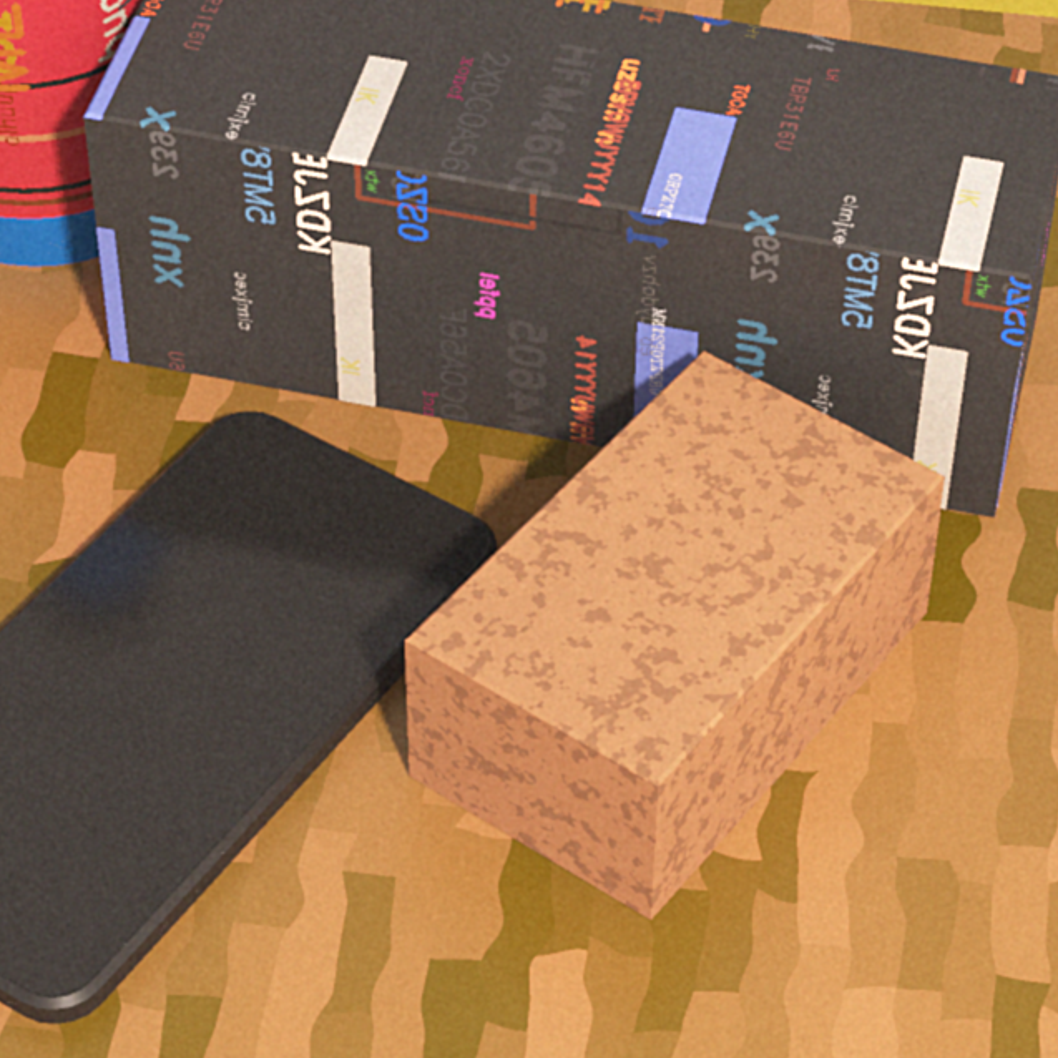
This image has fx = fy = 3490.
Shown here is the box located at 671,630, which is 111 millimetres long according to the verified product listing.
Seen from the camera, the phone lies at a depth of 715 millimetres.
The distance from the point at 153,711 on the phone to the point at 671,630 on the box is 111 millimetres.
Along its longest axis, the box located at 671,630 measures 111 millimetres.
